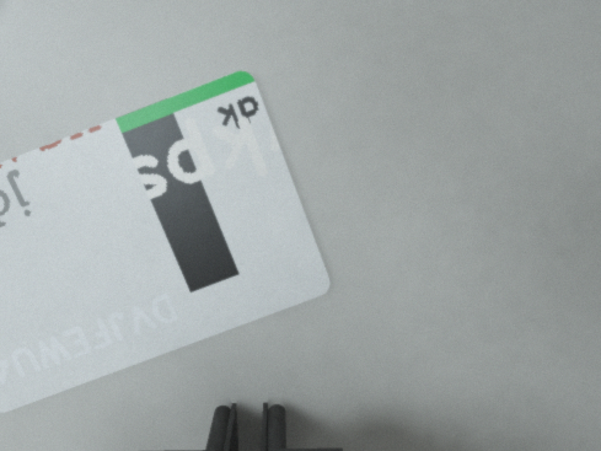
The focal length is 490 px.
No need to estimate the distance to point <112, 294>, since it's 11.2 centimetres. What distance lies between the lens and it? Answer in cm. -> 11.2 cm
